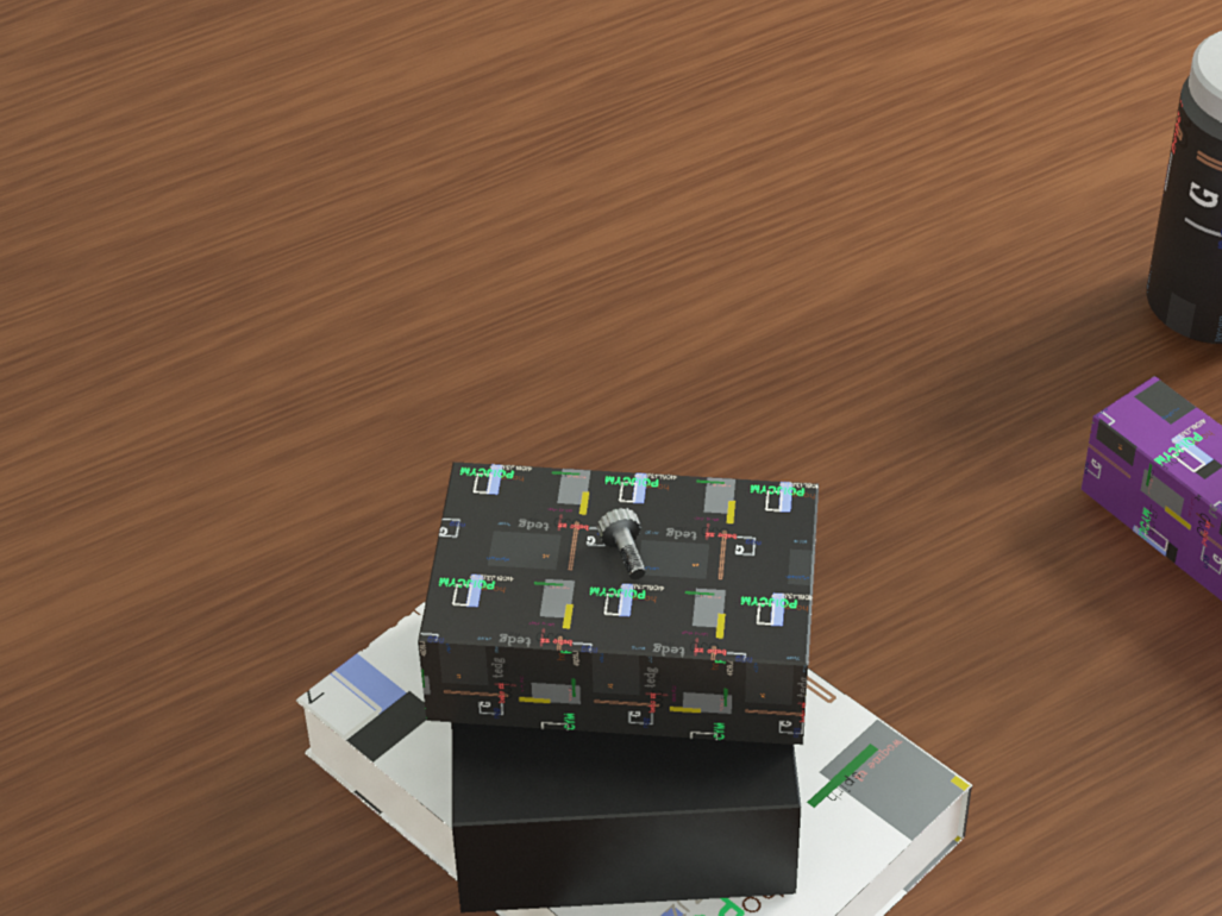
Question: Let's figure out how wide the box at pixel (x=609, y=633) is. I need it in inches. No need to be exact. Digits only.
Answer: 4

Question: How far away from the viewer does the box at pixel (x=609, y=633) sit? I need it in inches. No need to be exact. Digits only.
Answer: 34

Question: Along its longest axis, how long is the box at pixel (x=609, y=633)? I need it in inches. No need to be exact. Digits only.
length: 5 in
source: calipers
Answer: 5

